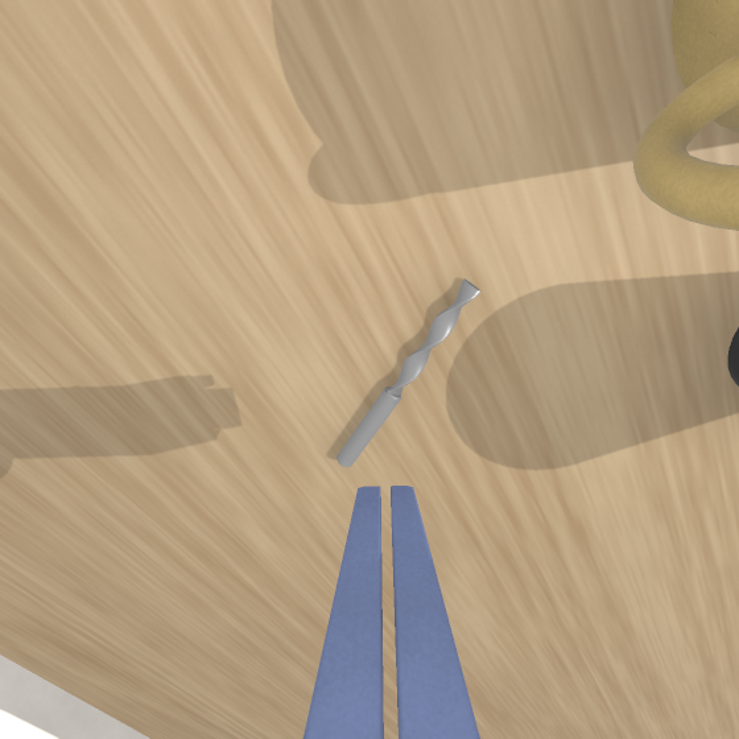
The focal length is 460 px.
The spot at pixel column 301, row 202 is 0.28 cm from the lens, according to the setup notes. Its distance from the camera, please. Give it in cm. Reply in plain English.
About 14.3 cm, going by the photo. Is 0.28 cm a typo?
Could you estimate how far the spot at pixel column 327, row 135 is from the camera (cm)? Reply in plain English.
Close to 13.4 cm.
